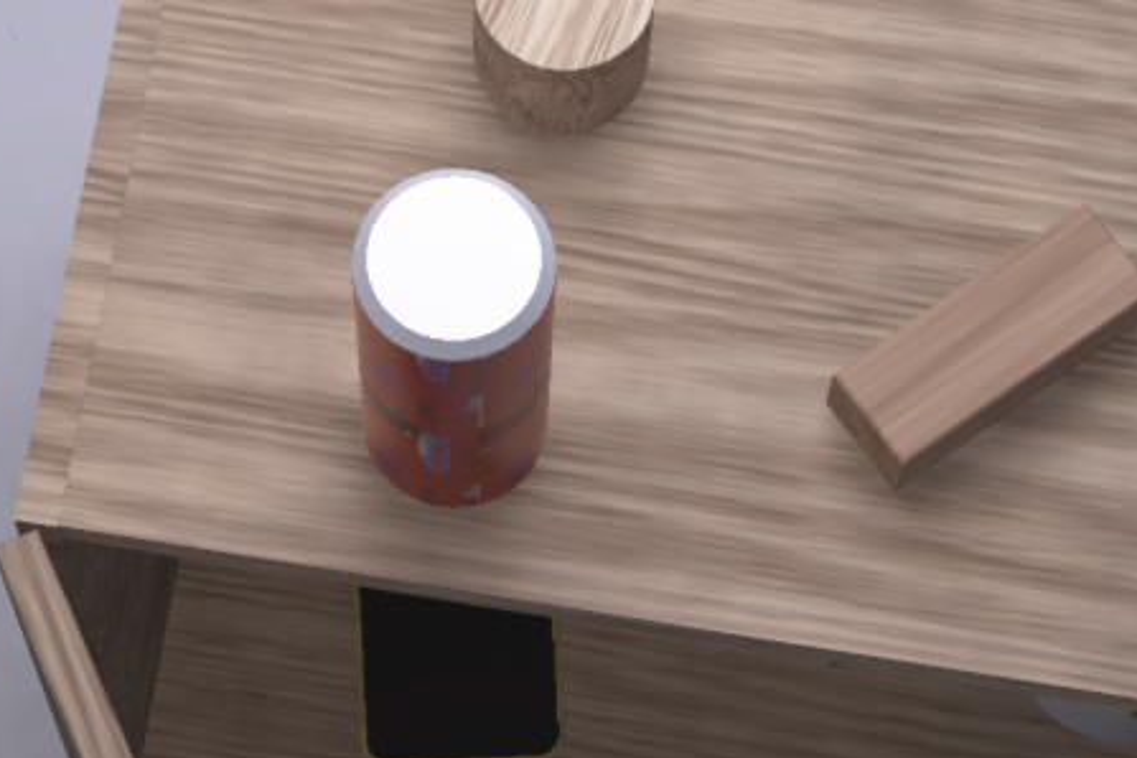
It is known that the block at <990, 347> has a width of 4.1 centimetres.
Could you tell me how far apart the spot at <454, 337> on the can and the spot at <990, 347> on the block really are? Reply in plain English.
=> It comes to 21.4 centimetres.
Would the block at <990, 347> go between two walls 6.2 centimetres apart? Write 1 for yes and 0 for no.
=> 1
